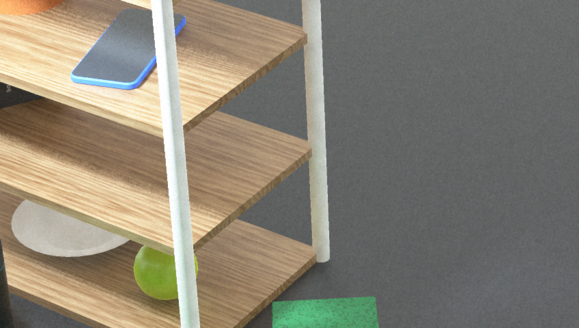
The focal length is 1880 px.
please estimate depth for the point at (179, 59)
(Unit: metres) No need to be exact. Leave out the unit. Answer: 2
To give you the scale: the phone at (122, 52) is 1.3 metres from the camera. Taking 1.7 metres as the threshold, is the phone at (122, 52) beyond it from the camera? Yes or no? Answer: no
